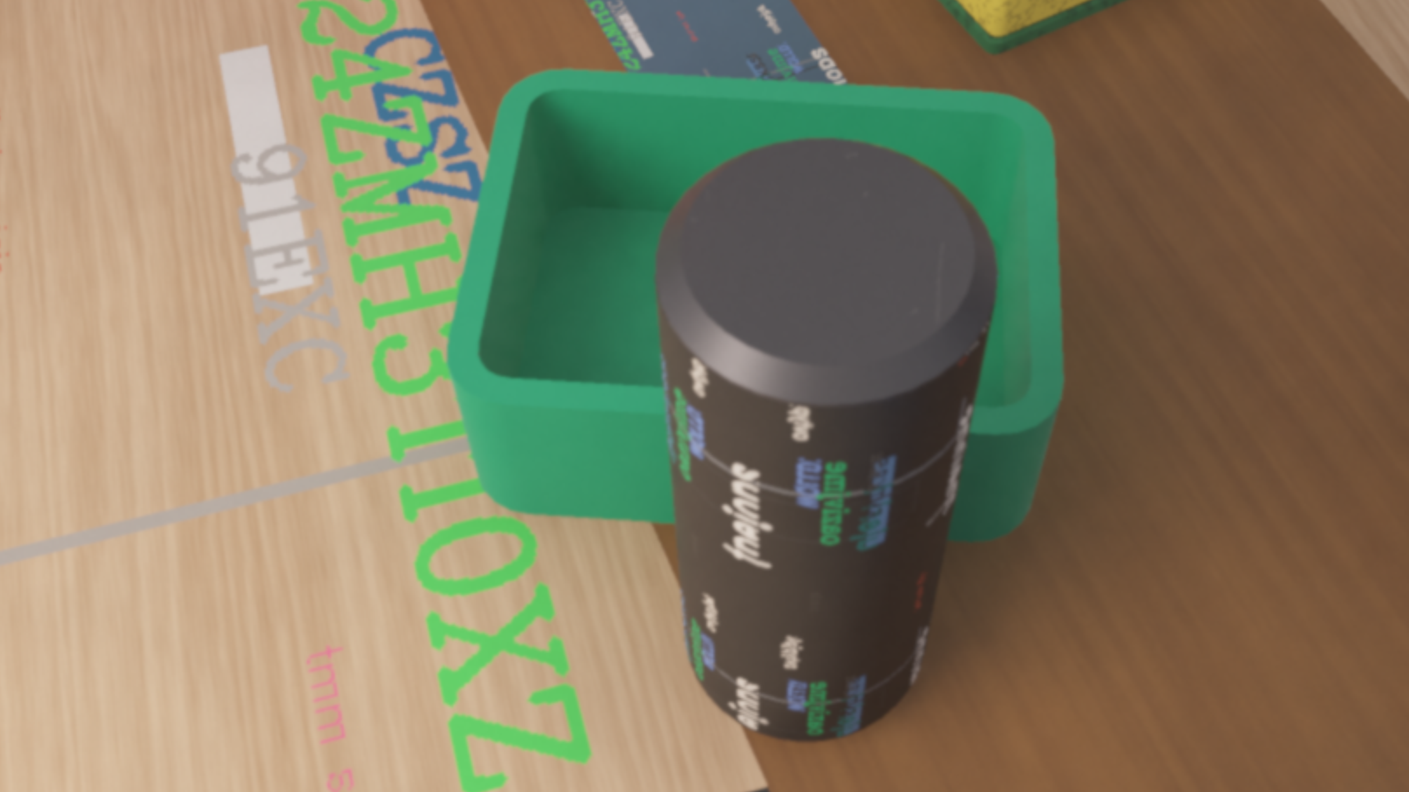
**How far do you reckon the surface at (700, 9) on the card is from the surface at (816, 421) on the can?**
261 mm.

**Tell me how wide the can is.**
49 mm.

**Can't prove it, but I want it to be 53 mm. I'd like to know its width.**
49 mm.

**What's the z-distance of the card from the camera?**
466 mm.

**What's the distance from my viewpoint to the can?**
238 mm.

